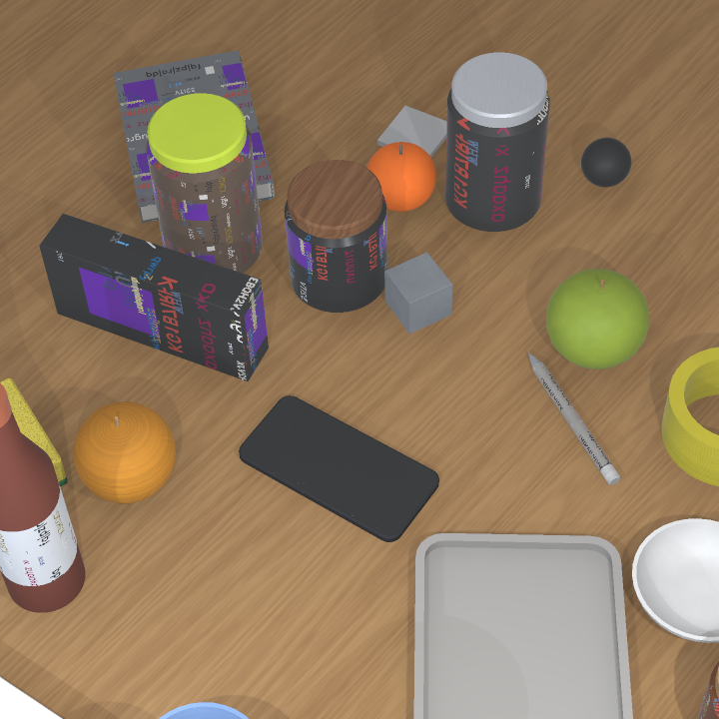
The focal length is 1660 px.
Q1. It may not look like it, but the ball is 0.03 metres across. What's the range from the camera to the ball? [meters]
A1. 1.04

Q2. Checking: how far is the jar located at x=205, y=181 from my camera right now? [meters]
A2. 0.96

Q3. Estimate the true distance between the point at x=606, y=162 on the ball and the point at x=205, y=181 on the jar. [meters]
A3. 0.26

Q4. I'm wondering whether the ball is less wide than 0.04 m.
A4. yes

